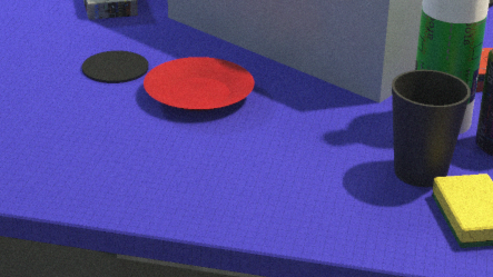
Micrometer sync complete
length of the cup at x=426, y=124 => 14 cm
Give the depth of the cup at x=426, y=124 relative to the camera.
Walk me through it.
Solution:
Physical span = 14.0 cm (given)
Edge pixels: (431, 70), (431, 186)
Apparent span = 186 - 70 = 116 px
Focal length ≈ 1000 px
Depth = focal length · physical span / apparent span = 1000 · 14.0 / 116 = 120.7 cm
